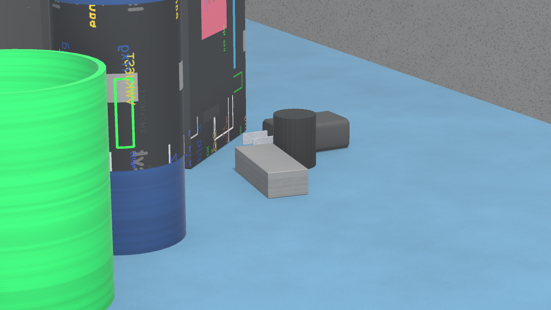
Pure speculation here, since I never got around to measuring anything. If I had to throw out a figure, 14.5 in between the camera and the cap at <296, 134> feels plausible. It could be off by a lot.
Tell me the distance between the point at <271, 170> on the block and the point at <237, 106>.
4.8 in
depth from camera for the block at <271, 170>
27.8 in
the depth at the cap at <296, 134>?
29.6 in
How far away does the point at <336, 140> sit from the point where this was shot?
31.3 in
